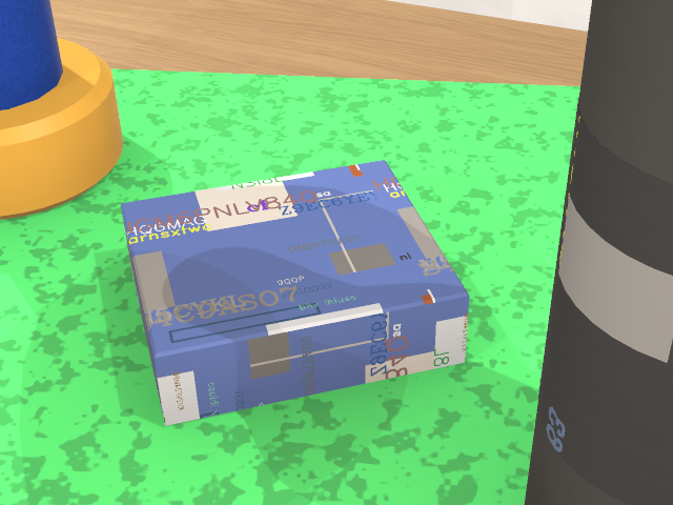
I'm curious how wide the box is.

8.7 cm.

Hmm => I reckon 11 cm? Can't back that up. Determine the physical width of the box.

8.7 cm.

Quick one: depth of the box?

29.2 cm.

